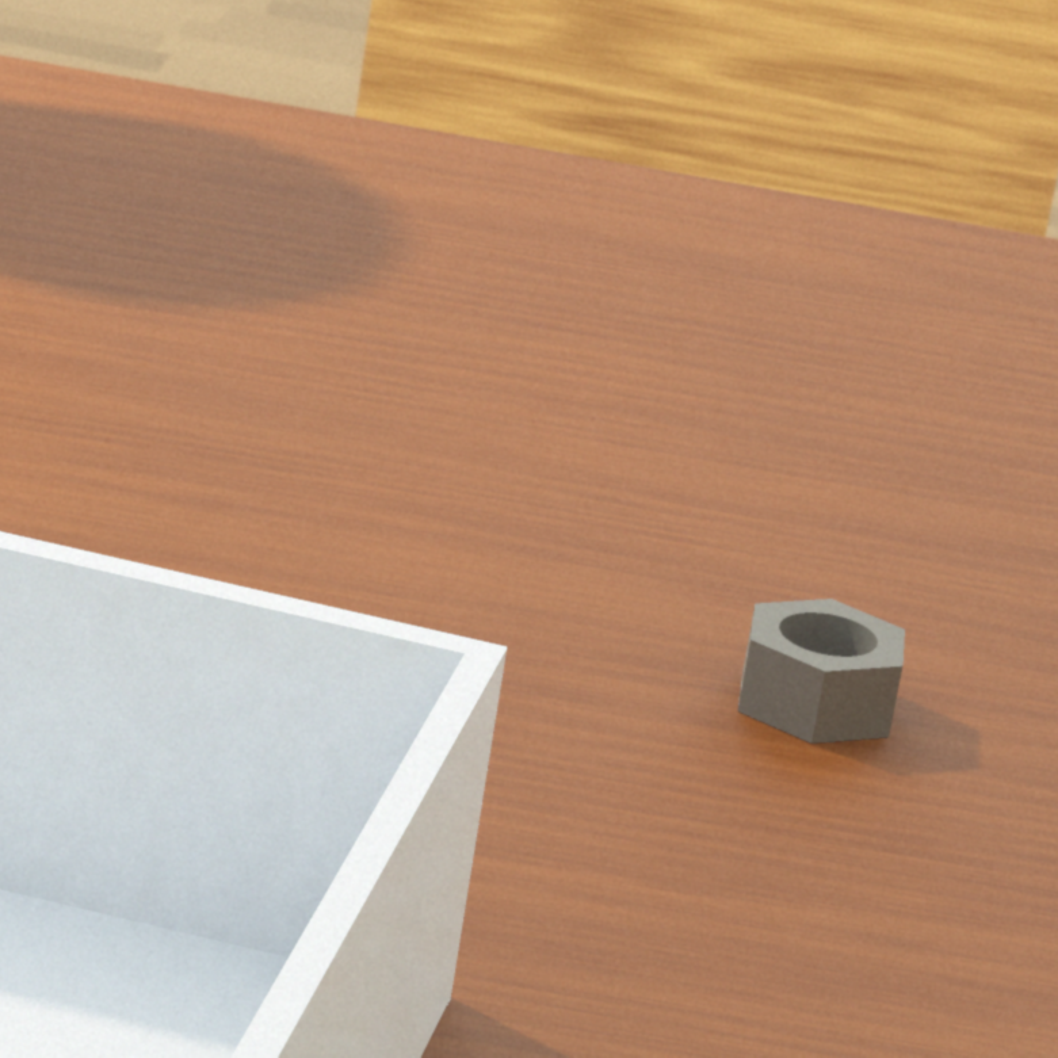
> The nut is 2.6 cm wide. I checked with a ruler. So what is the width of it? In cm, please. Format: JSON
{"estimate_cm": 2.6}
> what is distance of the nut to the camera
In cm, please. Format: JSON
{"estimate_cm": 78.8}
